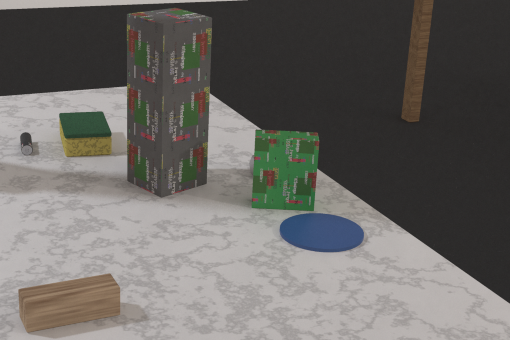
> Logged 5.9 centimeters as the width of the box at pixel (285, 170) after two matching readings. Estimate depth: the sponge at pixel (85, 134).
Depth: 94.7 centimeters.
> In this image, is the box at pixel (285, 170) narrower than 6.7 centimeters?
yes
